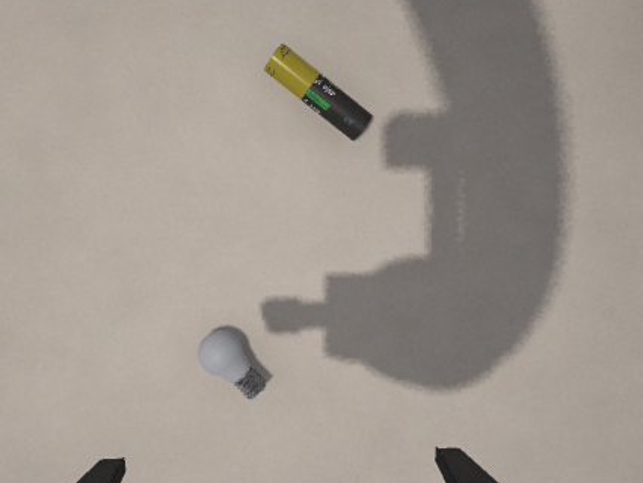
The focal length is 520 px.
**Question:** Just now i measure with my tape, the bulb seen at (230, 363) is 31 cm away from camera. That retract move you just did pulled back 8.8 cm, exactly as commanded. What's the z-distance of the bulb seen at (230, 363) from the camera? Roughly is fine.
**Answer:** 31 cm, as you mentioned.

